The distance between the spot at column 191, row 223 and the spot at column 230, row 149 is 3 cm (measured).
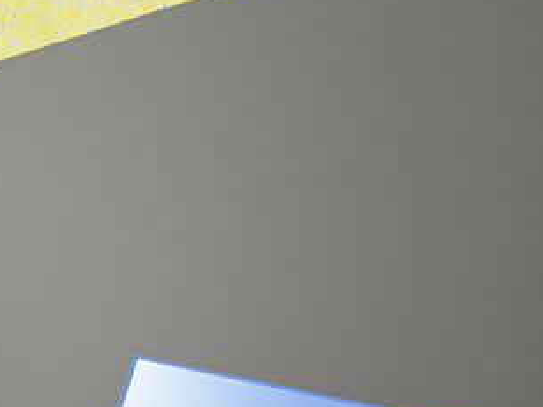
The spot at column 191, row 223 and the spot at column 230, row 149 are 3 cm apart.
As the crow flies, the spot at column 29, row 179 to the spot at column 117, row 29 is 7 cm.
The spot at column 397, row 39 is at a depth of 28 cm.
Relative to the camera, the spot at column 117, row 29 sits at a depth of 28 cm.
